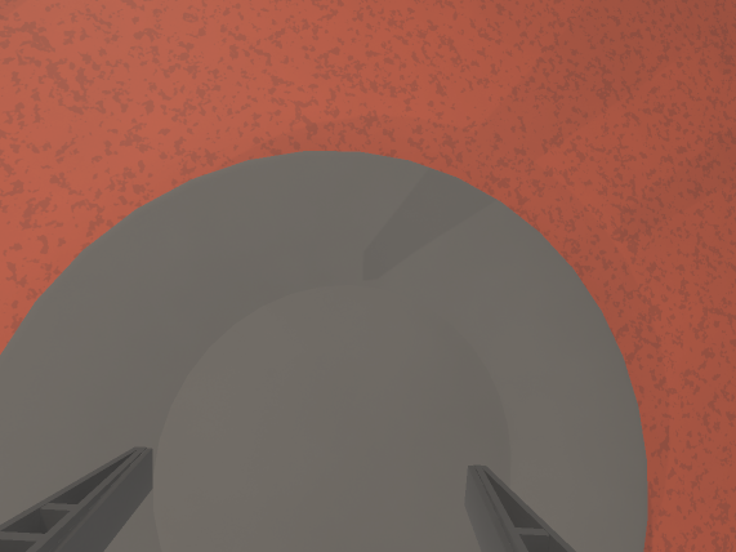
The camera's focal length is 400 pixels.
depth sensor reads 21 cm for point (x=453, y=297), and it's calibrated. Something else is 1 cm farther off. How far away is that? 22 cm.
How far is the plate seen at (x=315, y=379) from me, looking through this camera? 19.4 cm.
